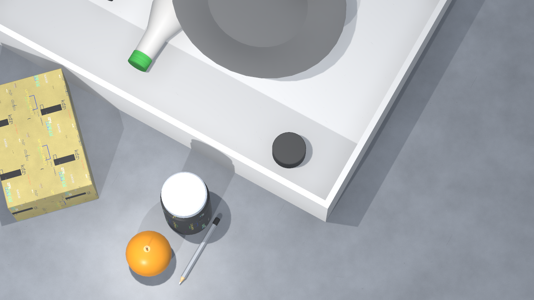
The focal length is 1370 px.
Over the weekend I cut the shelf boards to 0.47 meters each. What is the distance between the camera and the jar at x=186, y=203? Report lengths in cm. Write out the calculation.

Real size ≈ 6.4 cm
Endpoints: (162, 208), (209, 198)
Apparent size = √((209 - 162)² + (208 - 198)²) = 48 px
Distance from the camera = focal length × real size / apparent size = 1370 × 6.4 / 48 = 182.7 cm
